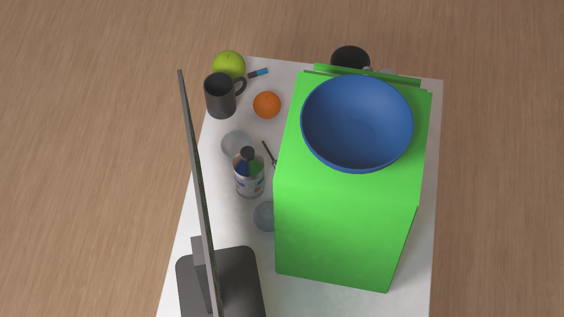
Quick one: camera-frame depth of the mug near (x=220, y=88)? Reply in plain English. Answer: I'd say 1.783 m.
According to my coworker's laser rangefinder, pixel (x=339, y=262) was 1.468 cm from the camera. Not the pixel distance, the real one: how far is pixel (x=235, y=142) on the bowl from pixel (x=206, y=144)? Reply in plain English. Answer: Approximately 0.066 m.
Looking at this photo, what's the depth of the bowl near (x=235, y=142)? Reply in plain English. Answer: Maybe 1.741 m.
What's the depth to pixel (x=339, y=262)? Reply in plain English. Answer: 1.468 cm can't be right. It looks like about 1.468 m.
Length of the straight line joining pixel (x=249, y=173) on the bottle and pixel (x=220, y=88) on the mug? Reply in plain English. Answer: The distance is about 0.294 m.
